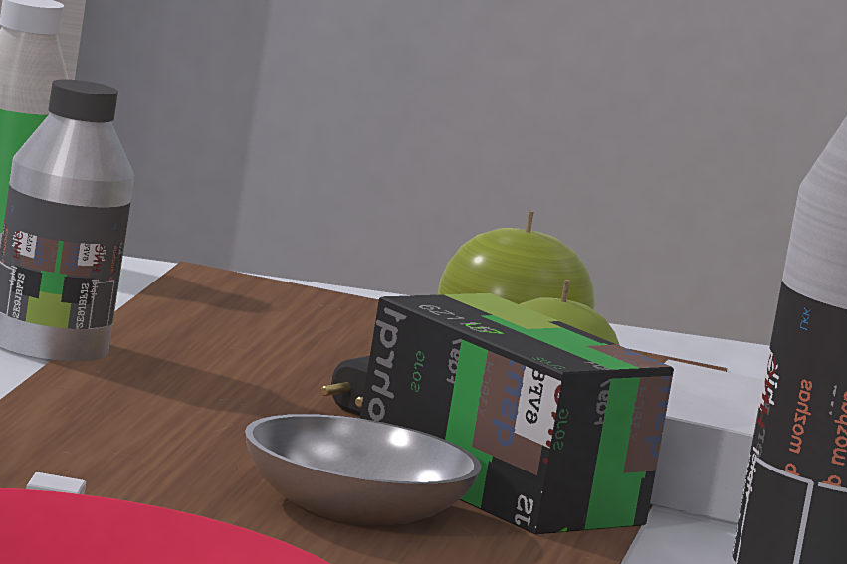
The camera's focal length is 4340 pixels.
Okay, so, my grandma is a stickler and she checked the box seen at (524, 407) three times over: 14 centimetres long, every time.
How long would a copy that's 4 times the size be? 56 centimetres.
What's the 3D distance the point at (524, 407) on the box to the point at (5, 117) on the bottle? 44 centimetres.
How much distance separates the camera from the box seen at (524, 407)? 187 centimetres.
